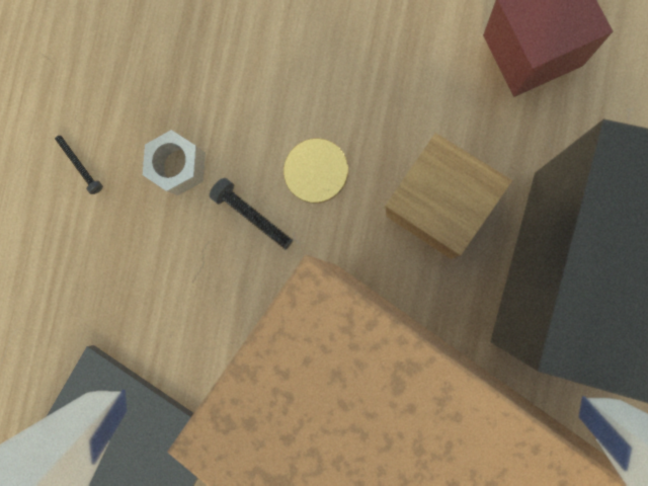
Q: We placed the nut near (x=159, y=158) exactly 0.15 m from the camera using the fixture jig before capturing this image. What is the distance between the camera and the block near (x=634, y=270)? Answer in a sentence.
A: The camera depth at the block near (x=634, y=270) is 0.092 m.
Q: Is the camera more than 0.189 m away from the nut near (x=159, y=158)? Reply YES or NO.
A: NO
